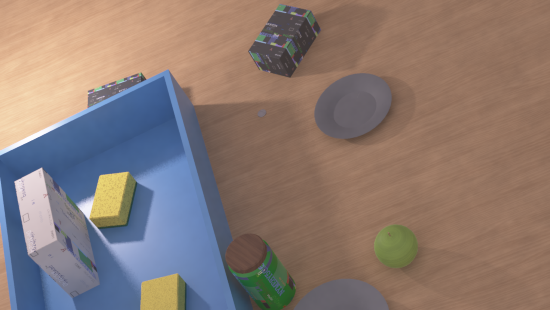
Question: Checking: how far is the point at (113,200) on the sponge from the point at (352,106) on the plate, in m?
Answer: Around 0.5 metres

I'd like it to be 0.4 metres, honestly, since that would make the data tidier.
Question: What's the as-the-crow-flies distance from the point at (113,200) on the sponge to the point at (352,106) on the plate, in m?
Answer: Around 0.5 metres

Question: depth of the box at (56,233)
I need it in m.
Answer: Around 2.18 metres

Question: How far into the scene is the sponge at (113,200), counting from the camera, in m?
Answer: Around 2.34 metres

